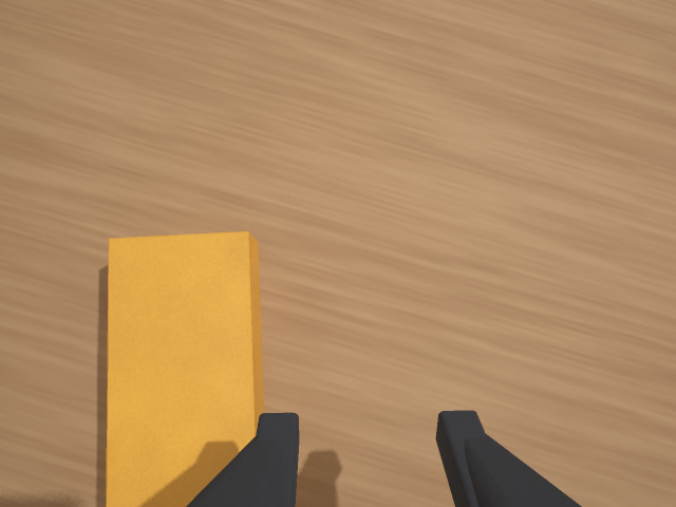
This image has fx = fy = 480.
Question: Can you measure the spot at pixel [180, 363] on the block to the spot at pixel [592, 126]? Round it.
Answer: 7in

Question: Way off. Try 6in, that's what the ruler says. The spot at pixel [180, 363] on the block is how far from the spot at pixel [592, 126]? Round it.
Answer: 6in

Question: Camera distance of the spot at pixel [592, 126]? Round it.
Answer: 6in

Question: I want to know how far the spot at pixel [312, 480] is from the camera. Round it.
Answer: 6in

